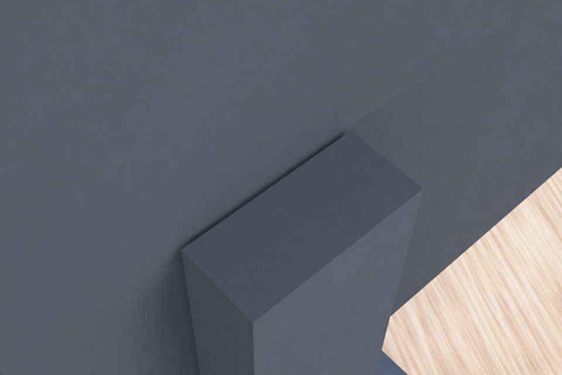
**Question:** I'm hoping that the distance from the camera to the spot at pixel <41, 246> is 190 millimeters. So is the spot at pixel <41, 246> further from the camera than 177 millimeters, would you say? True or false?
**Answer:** False.

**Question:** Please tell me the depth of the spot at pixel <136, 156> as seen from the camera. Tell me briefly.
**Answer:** Roughly 149 millimeters from the viewpoint.

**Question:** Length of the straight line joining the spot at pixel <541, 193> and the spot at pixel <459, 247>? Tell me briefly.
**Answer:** approx 217 millimeters

